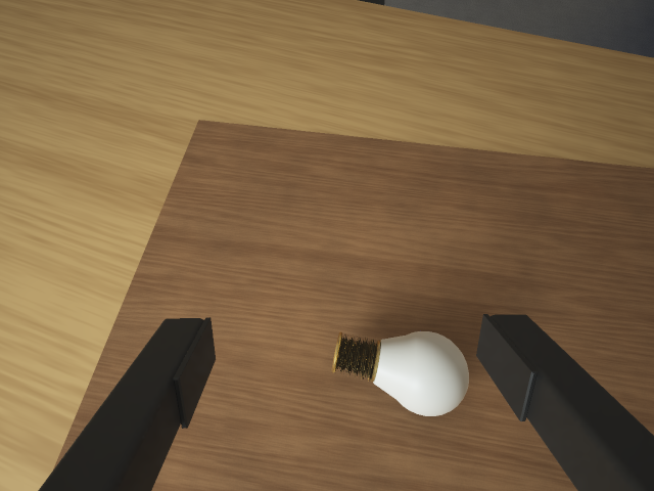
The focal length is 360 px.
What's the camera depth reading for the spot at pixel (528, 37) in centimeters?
39.3
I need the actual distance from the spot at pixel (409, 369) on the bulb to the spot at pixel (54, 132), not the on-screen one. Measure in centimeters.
37.6
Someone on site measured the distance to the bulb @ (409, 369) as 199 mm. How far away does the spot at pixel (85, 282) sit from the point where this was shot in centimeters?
27.2
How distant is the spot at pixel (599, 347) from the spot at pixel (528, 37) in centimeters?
33.2
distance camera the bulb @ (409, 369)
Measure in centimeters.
19.9
